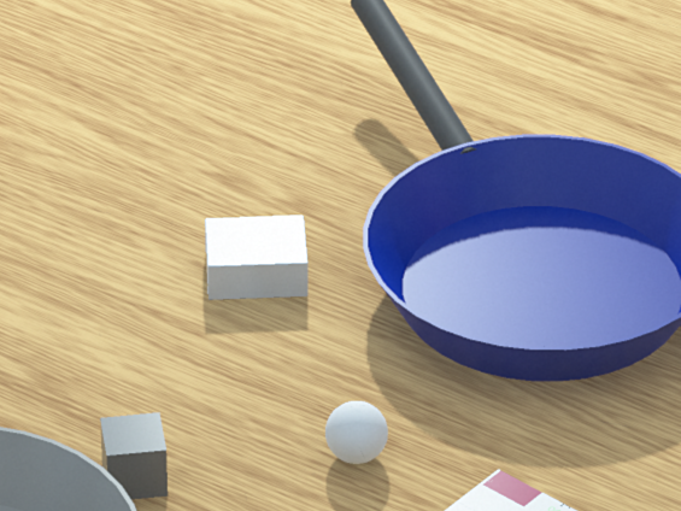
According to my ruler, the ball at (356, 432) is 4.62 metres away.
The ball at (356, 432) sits 4.62 metres from the camera.
